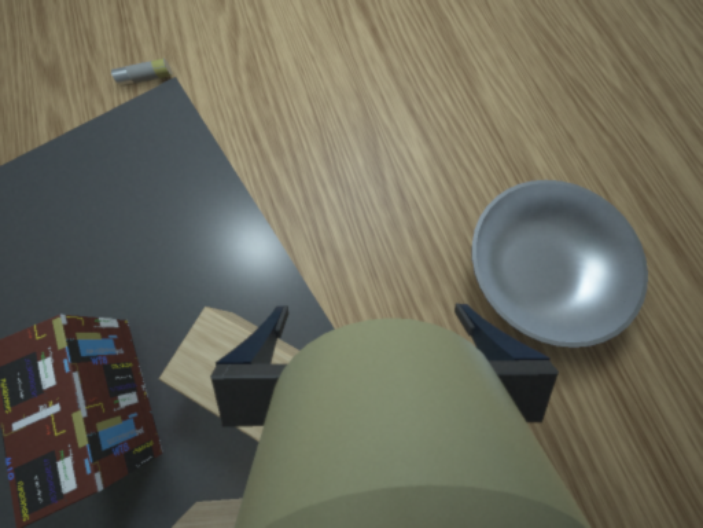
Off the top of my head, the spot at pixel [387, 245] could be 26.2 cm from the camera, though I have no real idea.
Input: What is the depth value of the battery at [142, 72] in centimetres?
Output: roughly 28.8 cm
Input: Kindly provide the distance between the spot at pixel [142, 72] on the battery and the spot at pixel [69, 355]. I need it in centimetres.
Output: roughly 26.1 cm
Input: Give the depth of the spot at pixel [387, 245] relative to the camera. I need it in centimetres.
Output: roughly 25.7 cm
